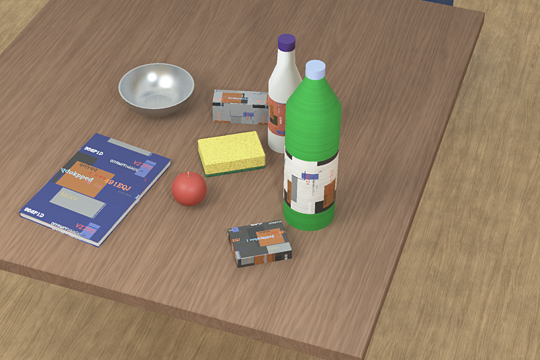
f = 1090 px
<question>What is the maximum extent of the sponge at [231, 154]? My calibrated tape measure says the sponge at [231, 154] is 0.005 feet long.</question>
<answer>About 0.4 feet, going by the photo. Is 0.005 feet a typo?</answer>
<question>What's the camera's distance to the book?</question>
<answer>6.2 feet</answer>
